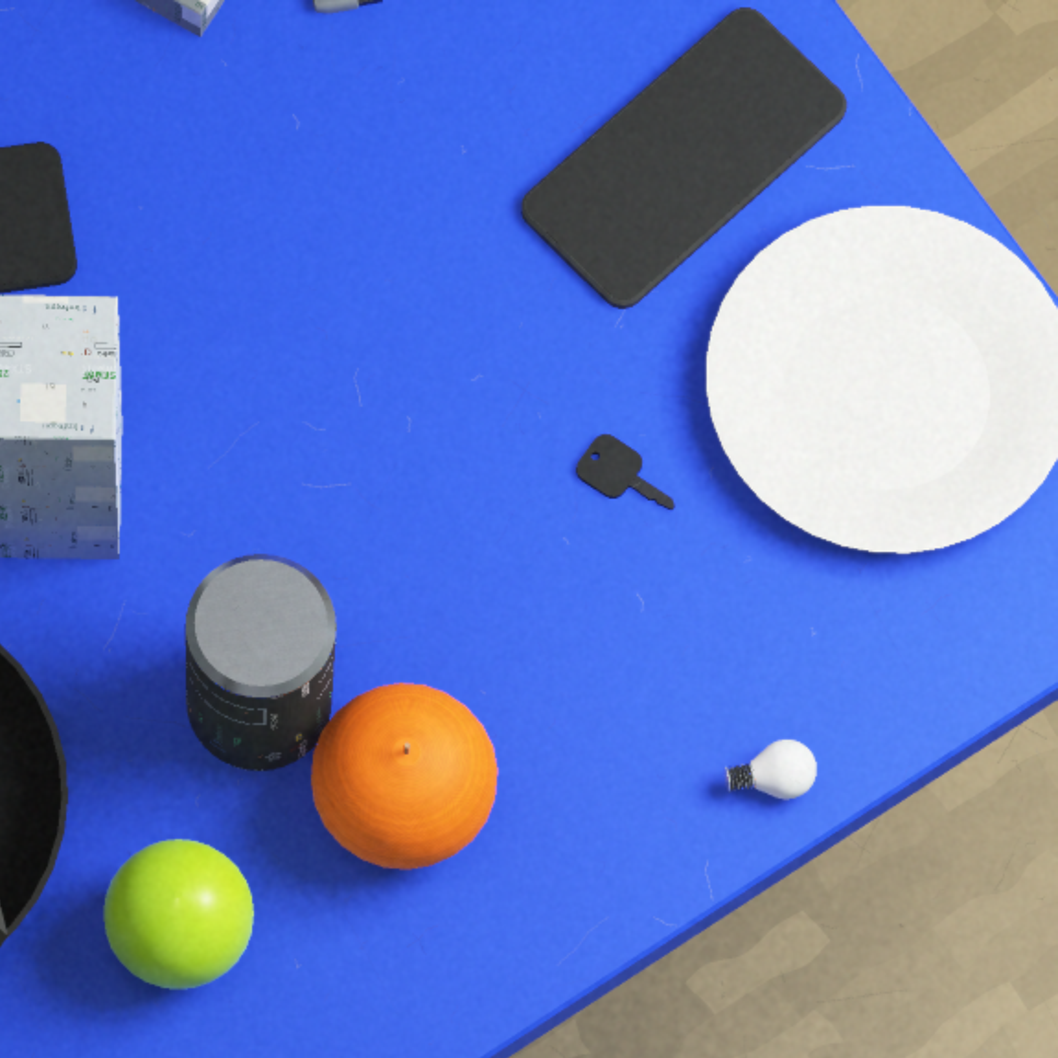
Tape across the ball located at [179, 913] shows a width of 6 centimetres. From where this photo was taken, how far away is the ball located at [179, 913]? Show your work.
True size ≈ 6.0 cm (your figure)
Edges: (126, 862), (231, 967)
Apparent size = √((231 - 126)² + (967 - 862)²) = 148 px
Focal length ≈ 6740 px
Depth = focal length × true size / apparent size = 6740 × 6.0 / 148 = 273.2 cm
